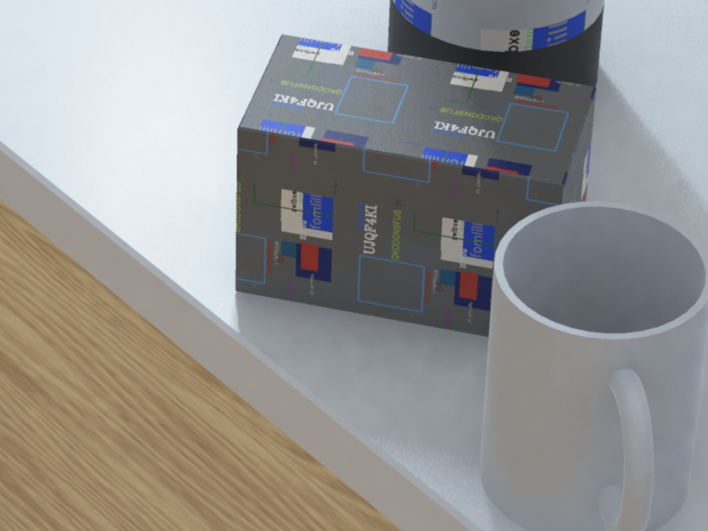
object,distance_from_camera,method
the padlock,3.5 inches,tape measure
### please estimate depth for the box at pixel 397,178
49.2 inches

